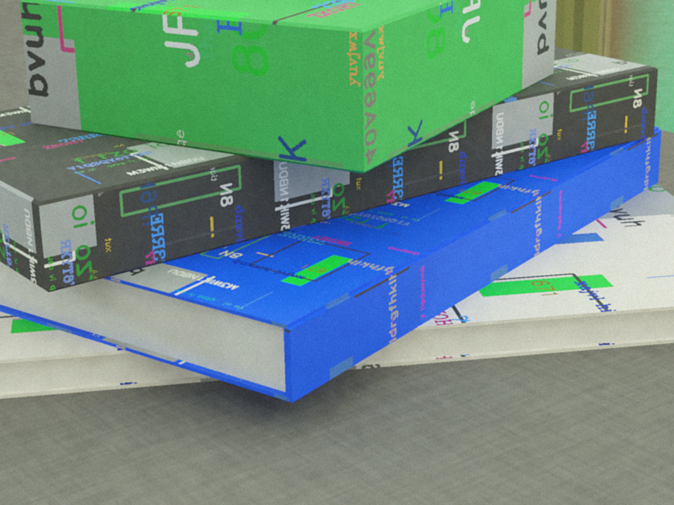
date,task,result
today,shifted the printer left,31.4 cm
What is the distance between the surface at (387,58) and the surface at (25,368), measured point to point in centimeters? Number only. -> 12.3
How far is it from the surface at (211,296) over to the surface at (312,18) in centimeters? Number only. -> 7.6
